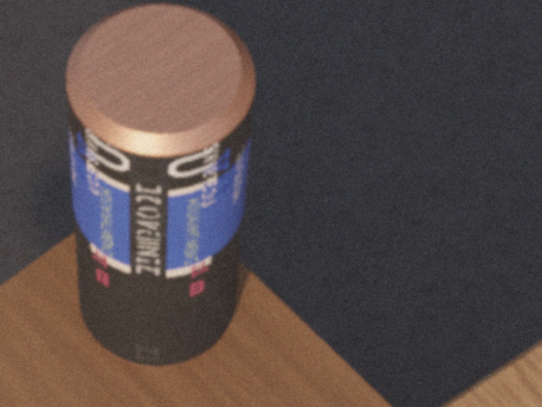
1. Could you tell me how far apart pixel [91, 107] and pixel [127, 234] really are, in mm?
50
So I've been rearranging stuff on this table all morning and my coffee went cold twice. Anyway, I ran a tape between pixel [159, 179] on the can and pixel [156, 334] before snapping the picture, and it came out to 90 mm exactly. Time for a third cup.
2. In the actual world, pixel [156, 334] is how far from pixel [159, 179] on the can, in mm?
90
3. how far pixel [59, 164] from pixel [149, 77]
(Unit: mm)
1017
